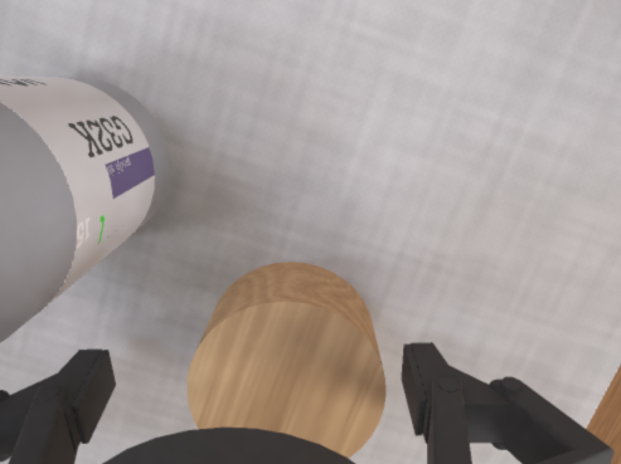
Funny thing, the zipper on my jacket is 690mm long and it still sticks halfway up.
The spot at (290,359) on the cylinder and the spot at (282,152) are 56mm apart.
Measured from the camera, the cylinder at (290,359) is 130mm away.
